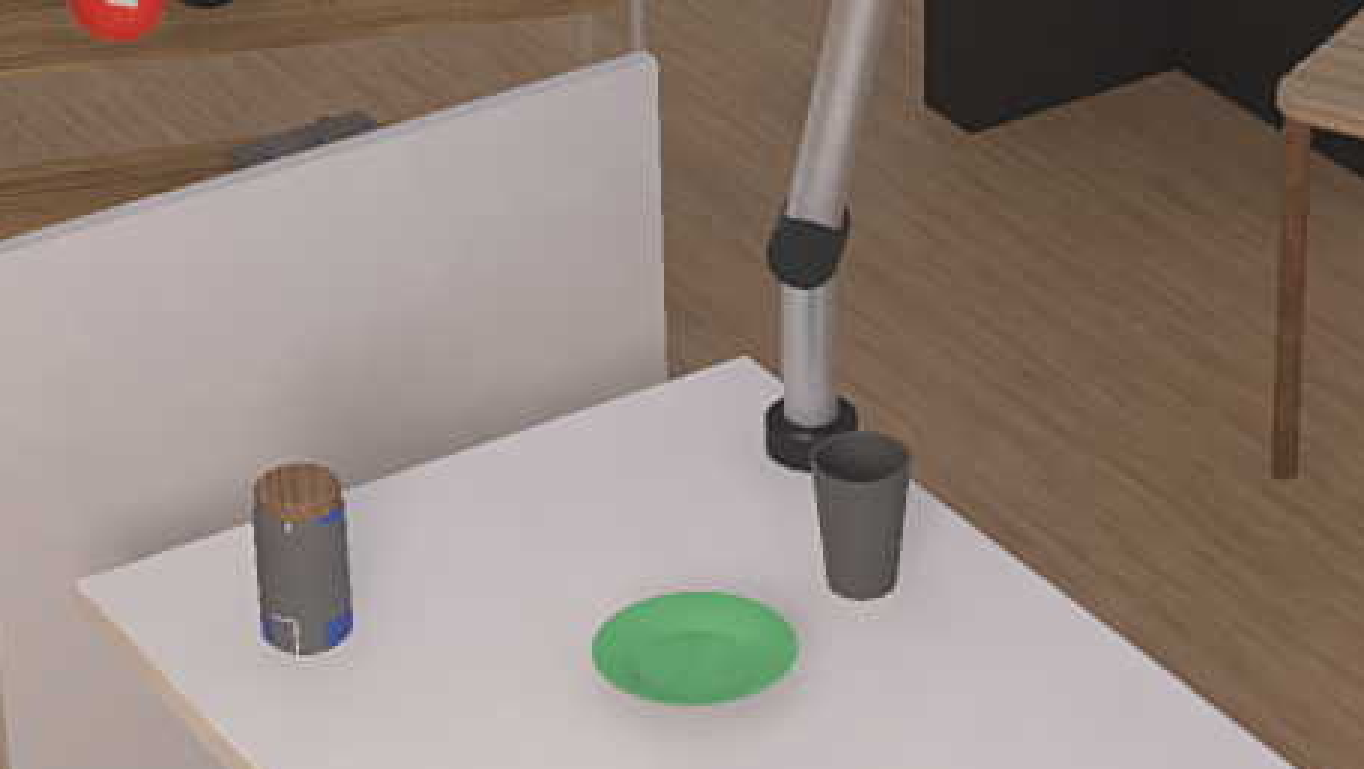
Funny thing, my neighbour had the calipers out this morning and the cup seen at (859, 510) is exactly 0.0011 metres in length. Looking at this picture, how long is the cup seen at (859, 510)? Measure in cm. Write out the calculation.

0.0011 metres can't be right, so I'll go by the picture.
Distance ~ 353.1 cm
Edge pixels: (861, 432), (861, 599)
Span in the image = 599 - 432 = 167 px
Focal length ~ 4700 px
Physical span = distance * span in the image / focal length = 353.1 * 167 / 4700 = 12.5 cm
